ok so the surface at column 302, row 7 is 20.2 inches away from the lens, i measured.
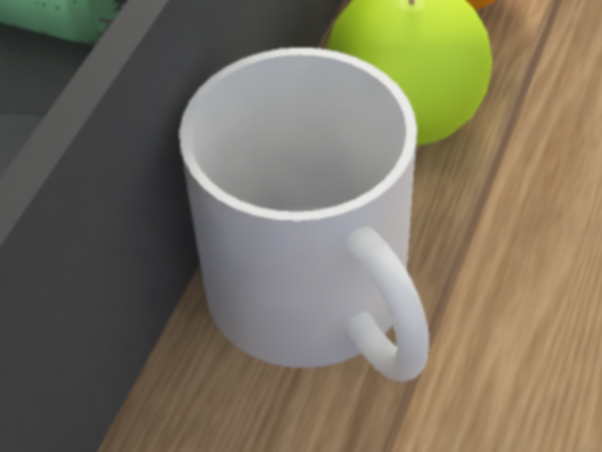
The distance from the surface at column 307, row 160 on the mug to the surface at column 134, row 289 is 3.7 inches.
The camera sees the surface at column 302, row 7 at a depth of 20.2 inches.
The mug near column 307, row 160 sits 18.2 inches from the camera.
